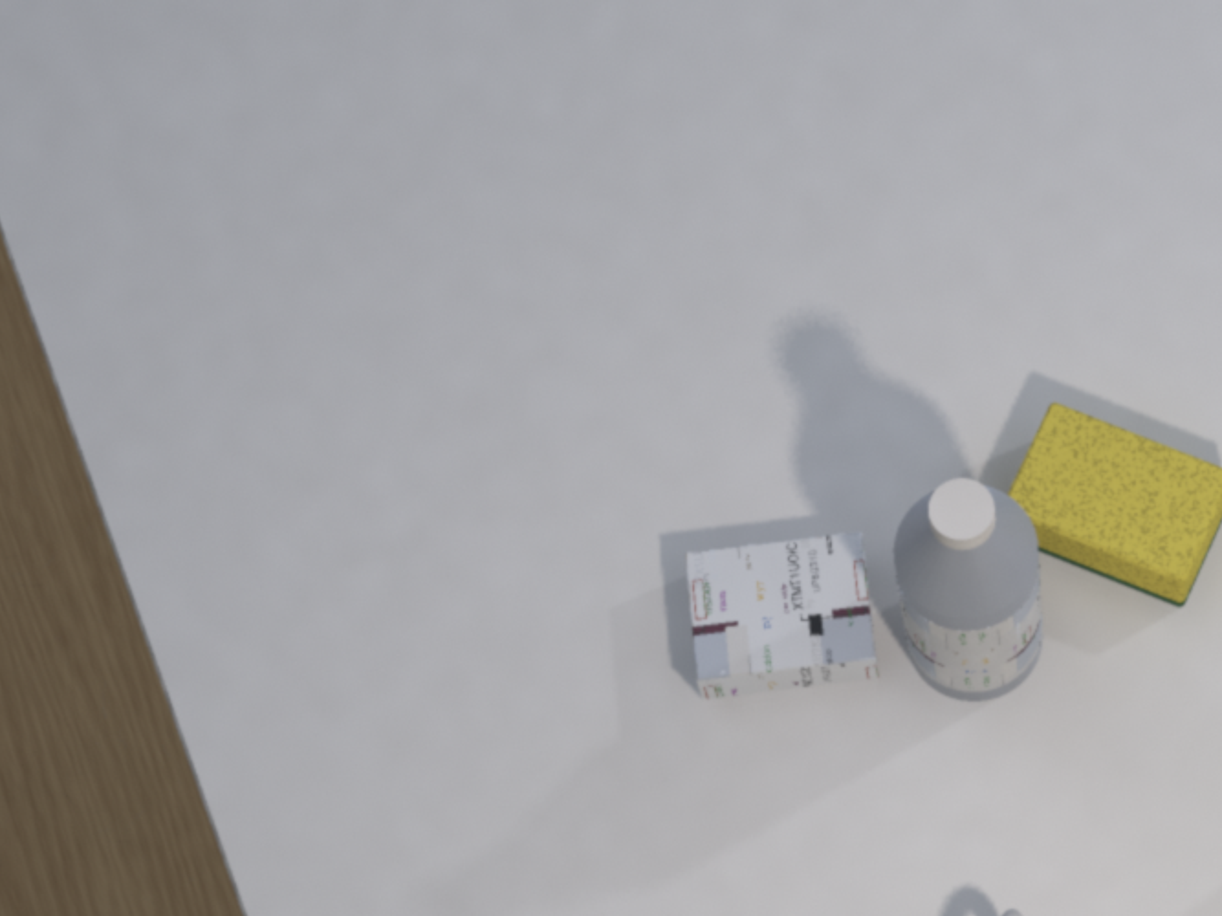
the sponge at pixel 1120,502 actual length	10 centimeters.
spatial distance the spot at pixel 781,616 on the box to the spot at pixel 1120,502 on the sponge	18 centimeters.
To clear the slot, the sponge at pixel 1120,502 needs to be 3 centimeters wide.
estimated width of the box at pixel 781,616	9 centimeters.
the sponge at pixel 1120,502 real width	7 centimeters.
